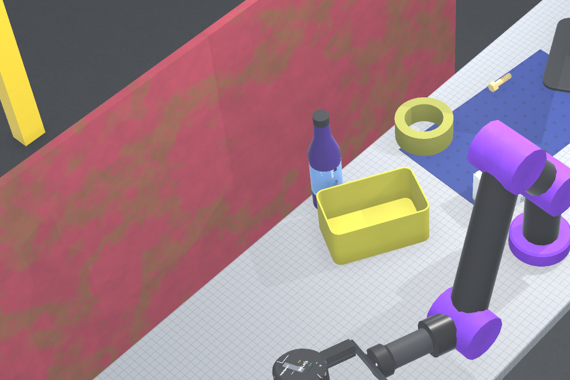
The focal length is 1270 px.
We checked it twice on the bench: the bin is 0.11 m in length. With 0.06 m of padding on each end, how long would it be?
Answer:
0.23 m
